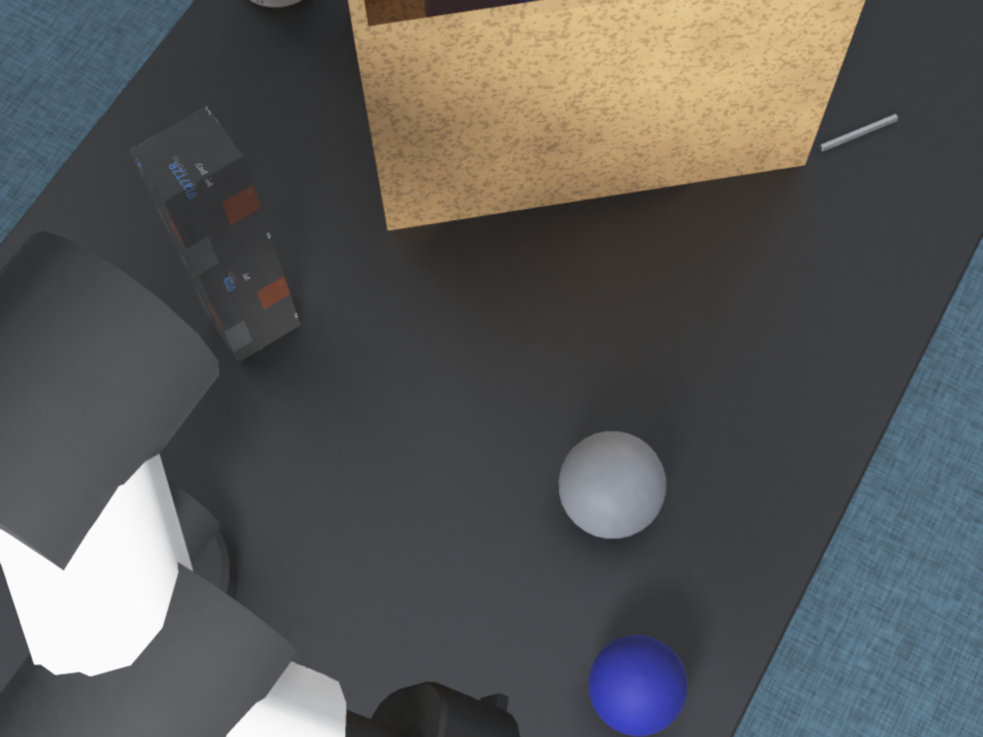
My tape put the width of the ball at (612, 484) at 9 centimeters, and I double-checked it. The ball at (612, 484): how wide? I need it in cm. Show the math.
Physical size: about 9.0 cm (your figure)
Answer: 9.0 cm
